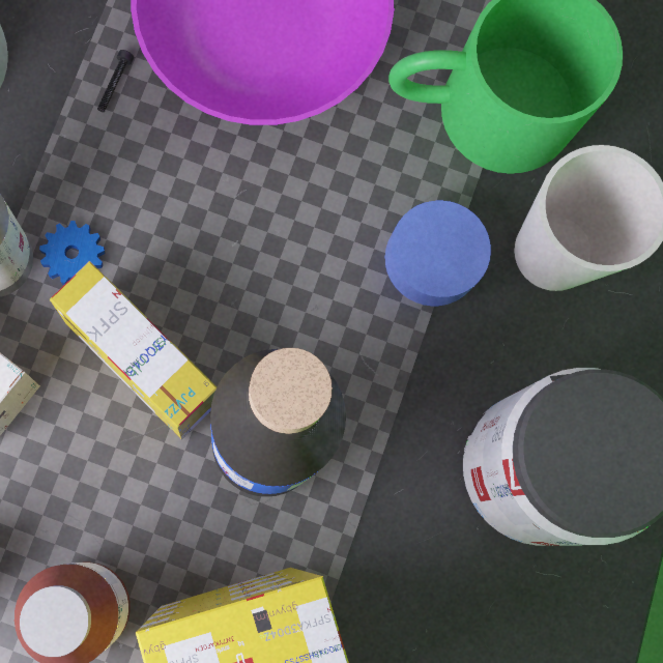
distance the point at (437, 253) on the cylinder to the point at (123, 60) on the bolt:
21.3 cm
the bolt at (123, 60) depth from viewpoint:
70 cm
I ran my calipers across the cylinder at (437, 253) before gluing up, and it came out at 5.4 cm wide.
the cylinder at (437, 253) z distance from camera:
60.9 cm
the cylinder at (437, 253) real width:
5.4 cm
